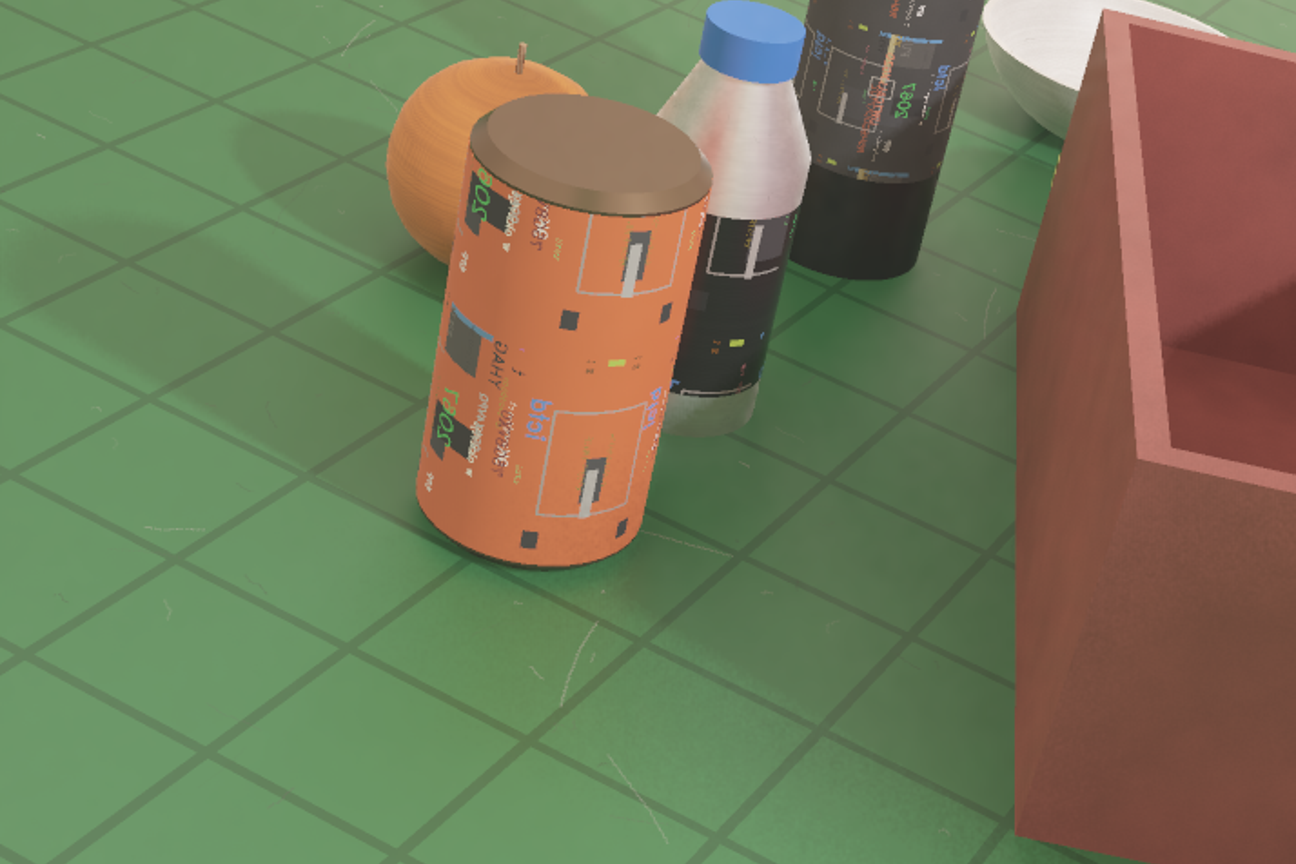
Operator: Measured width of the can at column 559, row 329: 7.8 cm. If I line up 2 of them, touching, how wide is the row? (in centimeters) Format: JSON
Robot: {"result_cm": 15.6}
